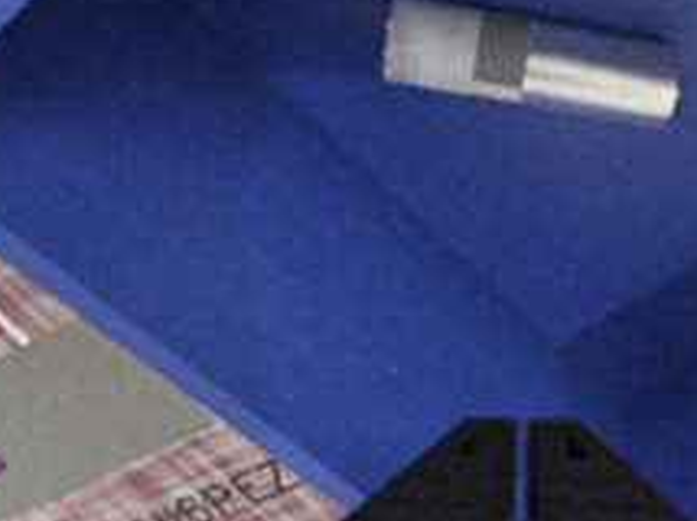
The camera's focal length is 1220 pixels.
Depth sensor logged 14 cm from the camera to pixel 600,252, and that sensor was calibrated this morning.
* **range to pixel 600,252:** 14 cm
